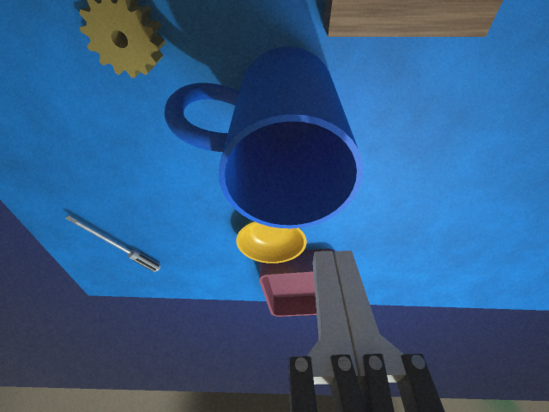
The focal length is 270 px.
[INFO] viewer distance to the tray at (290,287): 39.9 cm
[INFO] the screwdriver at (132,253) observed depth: 33.4 cm
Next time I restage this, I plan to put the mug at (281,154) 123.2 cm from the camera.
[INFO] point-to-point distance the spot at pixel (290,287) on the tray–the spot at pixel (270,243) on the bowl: 10.9 cm
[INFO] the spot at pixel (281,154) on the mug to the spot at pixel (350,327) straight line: 13.7 cm
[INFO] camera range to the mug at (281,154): 21 cm
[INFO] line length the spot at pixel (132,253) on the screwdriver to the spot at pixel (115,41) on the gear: 24.3 cm
